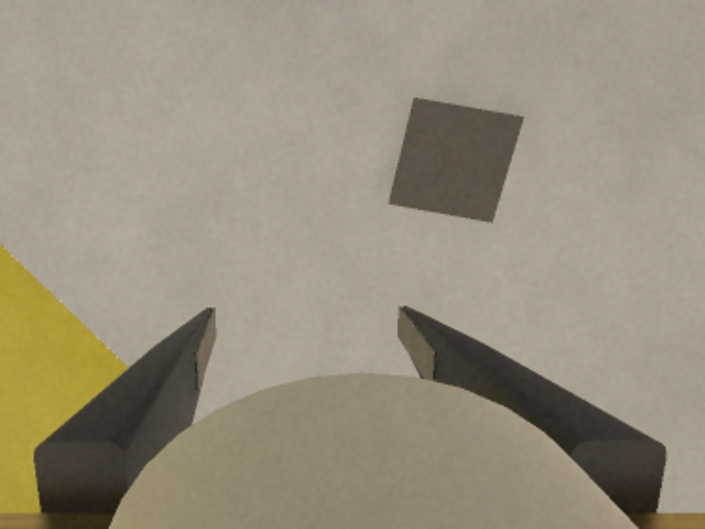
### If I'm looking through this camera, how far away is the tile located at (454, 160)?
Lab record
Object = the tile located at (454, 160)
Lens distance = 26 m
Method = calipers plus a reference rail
About 25.5 cm, going by the photo. Is 26 m a typo?

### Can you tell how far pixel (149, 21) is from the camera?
Approximately 20.9 cm.

